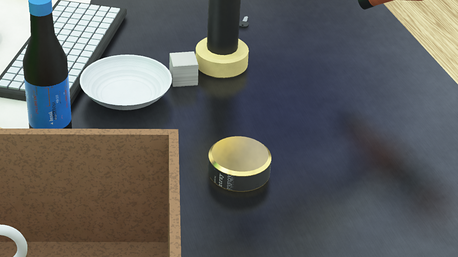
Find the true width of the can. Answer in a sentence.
Measured across, the can comes to 8.3 cm.
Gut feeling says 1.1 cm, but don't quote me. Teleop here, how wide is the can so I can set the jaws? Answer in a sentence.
For the can, the width is 8.3 cm.
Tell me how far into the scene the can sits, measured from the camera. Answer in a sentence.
The depth of the can is 115.8 cm.
